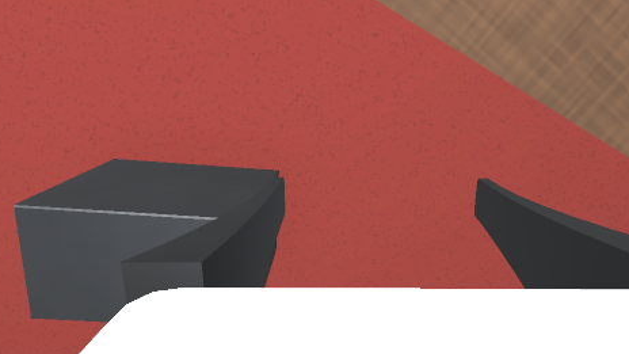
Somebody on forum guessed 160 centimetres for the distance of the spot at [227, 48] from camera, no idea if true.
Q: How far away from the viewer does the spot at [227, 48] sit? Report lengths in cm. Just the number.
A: 24.1
